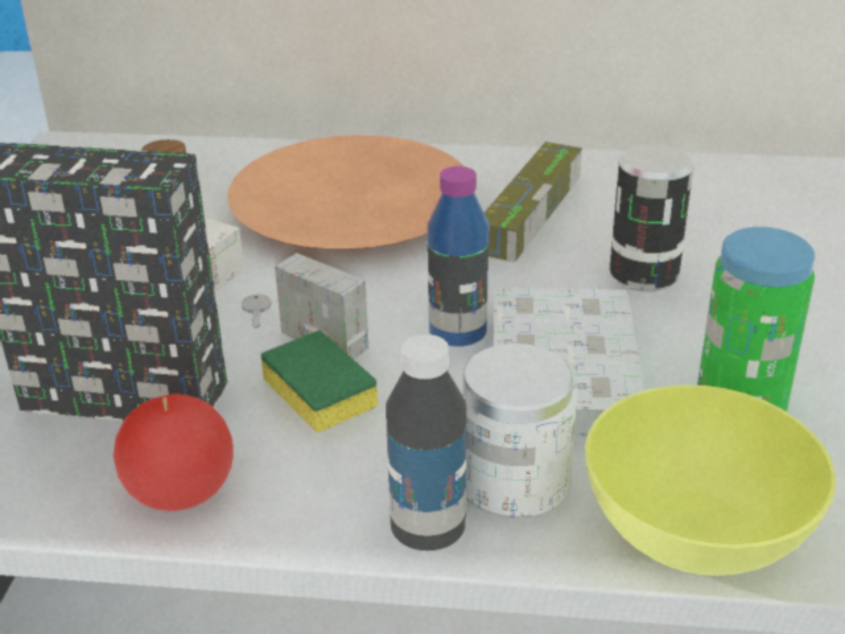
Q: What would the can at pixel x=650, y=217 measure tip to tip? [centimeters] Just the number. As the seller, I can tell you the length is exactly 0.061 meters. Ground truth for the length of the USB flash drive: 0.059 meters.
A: 6.1
